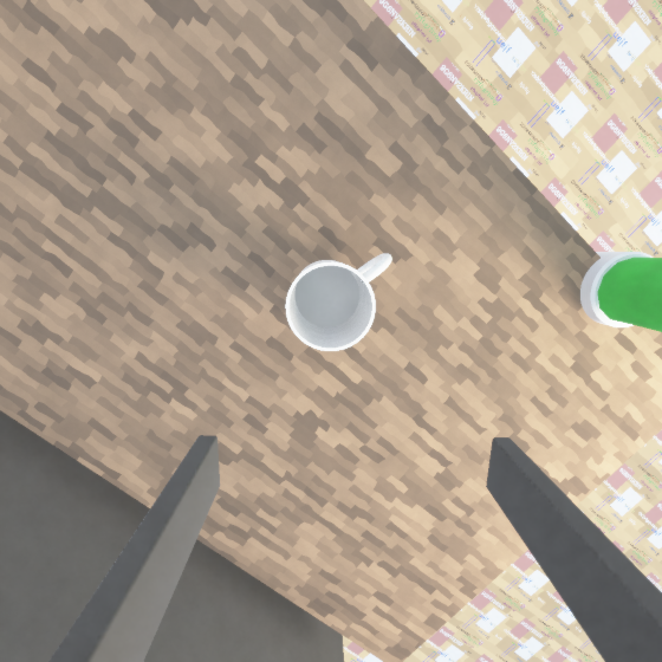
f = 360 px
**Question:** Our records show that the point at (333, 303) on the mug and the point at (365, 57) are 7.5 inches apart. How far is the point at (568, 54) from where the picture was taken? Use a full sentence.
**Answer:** In camera coordinates, the point at (568, 54) has a depth of 34.4 inches.

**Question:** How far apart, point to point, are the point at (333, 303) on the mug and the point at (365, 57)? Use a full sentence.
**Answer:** The vector from the point at (333, 303) on the mug to the point at (365, 57) has a length of 7.5 inches.

